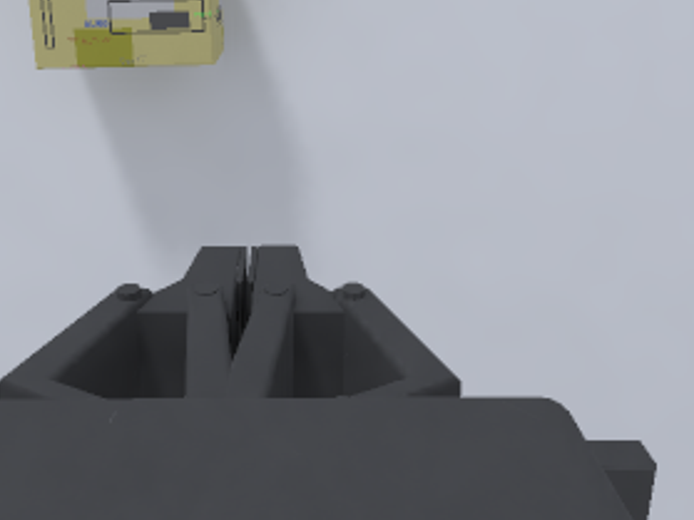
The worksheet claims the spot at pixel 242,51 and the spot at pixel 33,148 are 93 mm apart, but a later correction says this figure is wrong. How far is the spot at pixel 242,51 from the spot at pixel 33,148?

104 mm.

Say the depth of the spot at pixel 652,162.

329 mm.

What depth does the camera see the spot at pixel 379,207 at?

325 mm.

